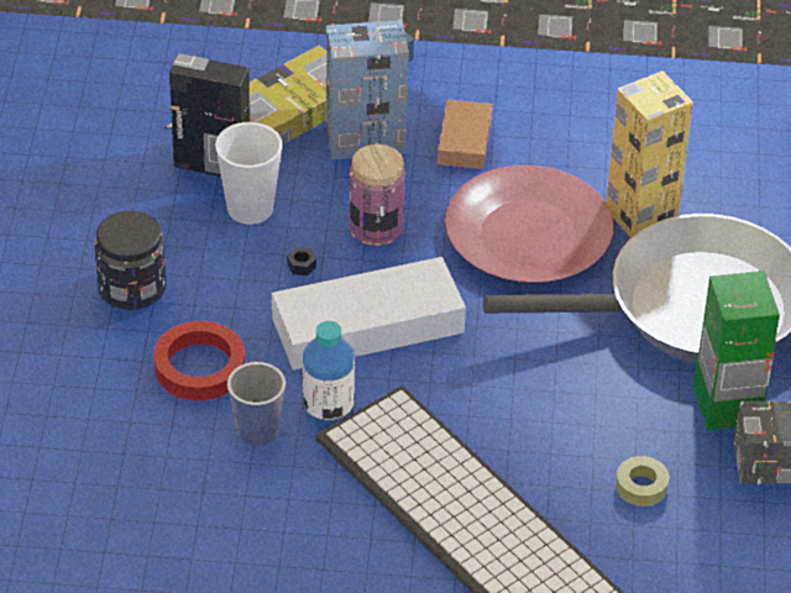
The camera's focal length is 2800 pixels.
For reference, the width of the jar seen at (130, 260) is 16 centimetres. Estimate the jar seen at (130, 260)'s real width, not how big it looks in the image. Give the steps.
True span ≈ 16.0 cm (given)
So the width is 16.0 cm.
